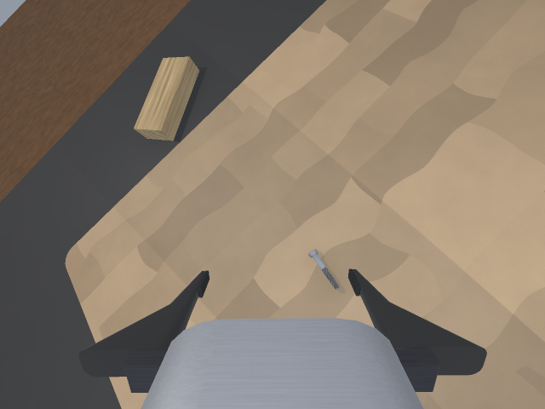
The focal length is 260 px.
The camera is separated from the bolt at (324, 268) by 8.7 inches.
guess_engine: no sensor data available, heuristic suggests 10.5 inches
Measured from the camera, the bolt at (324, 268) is 8.7 inches away.
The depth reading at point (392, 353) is 2.6 inches.
